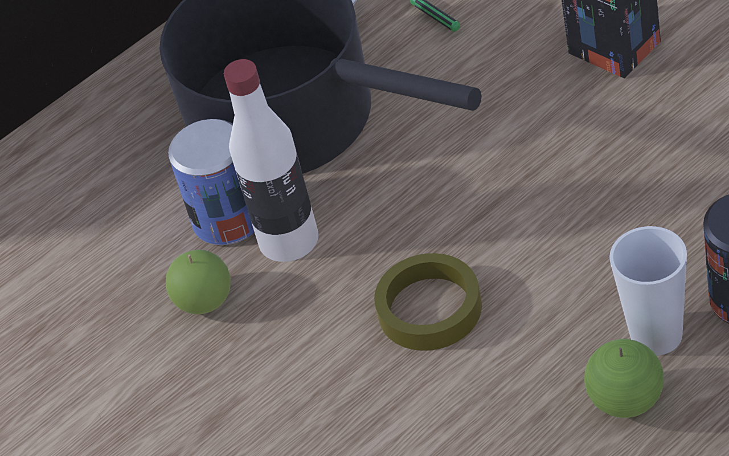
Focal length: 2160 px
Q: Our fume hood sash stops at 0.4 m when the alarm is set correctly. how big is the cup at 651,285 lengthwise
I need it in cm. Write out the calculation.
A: Depth ≈ 192.1 cm
Endpoints: (643, 343), (649, 226)
Span in pixels = √((649 − 643)² + (343 − 226)²) = 117 px
Physical span = depth × span in pixels / focal length = 192.1 × 117 / 2160 = 10.4 cm
